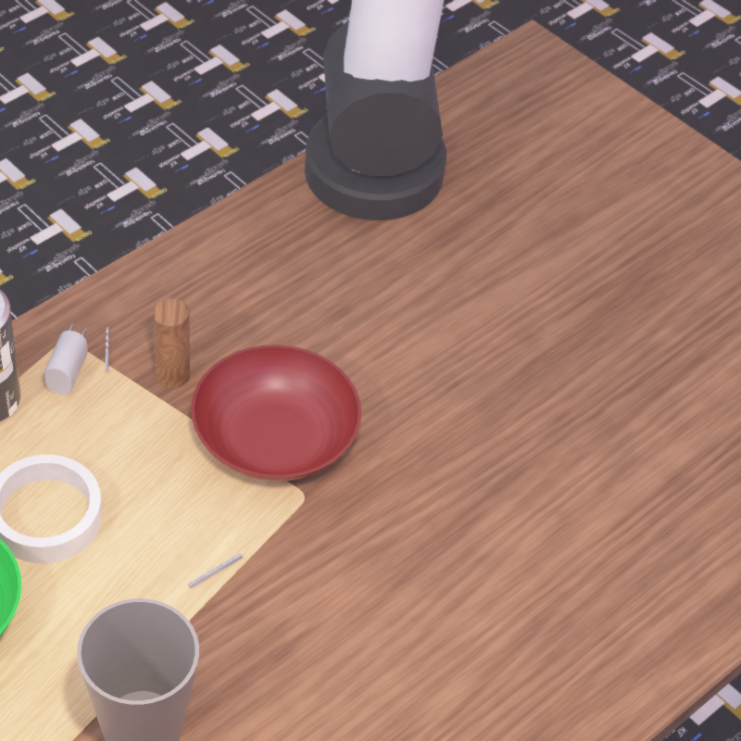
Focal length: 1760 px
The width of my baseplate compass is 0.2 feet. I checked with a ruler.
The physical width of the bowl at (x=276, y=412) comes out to 0.5 feet.
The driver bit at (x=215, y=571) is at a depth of 4.7 feet.
